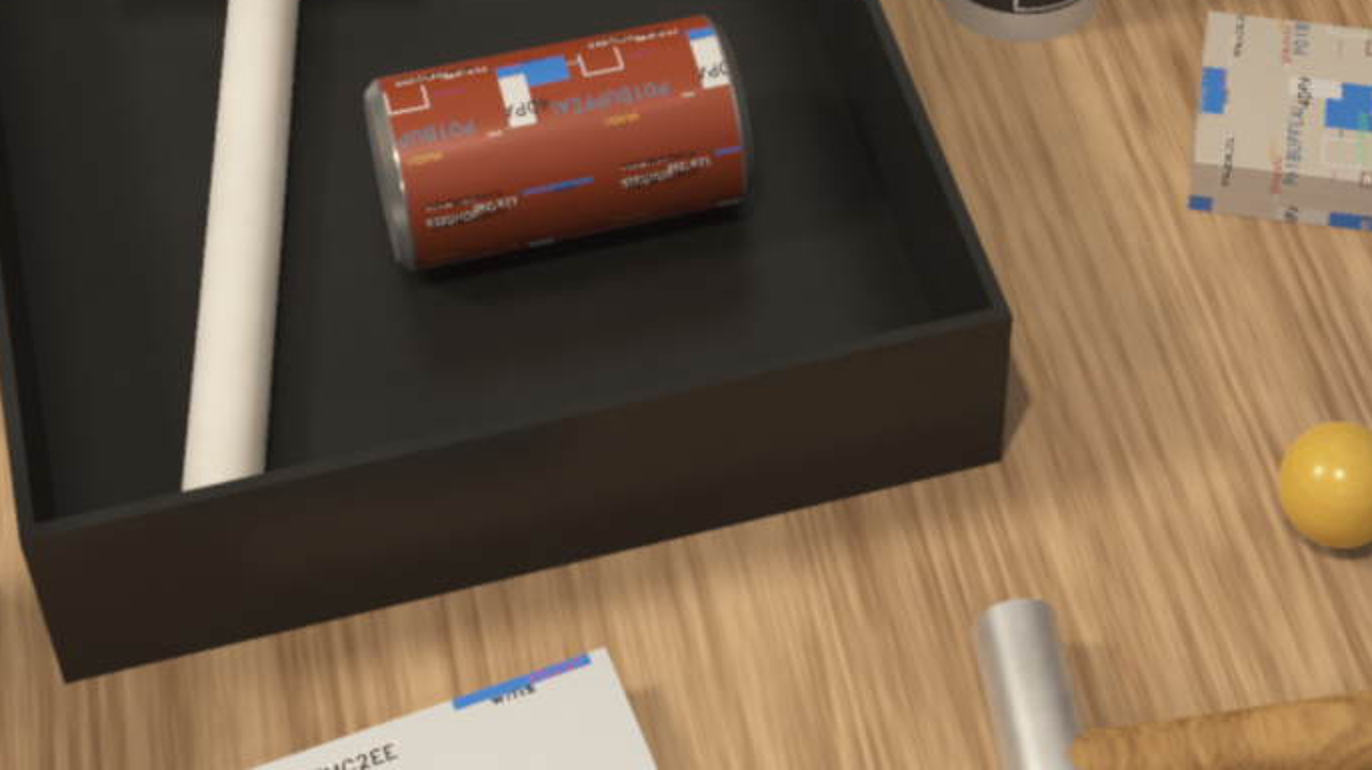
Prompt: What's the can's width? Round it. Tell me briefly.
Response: I'd put it at 6 centimetres.

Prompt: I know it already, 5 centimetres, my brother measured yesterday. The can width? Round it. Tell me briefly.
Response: Using the given value, 5 centimetres.

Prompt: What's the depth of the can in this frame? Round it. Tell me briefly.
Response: Depth: 79 centimetres.

